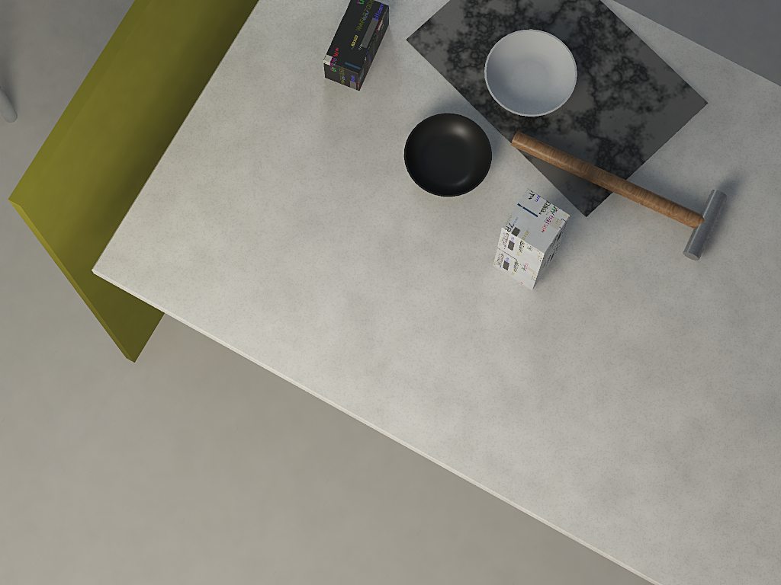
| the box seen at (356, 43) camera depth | 2.69 m. |
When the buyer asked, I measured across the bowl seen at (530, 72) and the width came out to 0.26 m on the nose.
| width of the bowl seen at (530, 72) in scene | 0.26 m. |
